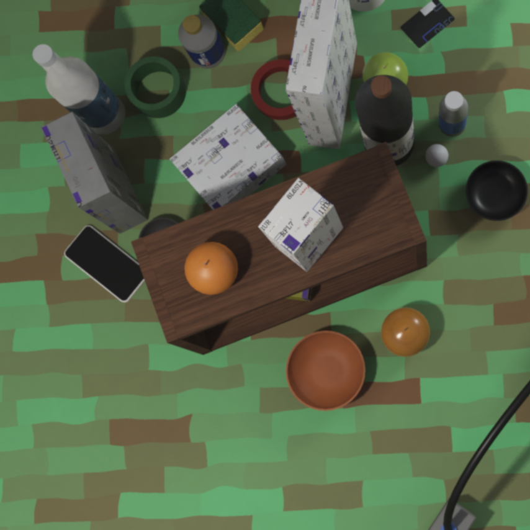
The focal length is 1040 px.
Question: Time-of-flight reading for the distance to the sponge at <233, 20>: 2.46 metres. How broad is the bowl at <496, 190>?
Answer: 0.14 metres

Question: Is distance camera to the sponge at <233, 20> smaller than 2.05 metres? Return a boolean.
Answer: false

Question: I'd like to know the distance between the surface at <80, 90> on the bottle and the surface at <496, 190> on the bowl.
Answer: 0.95 metres

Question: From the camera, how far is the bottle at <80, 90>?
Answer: 2.23 metres

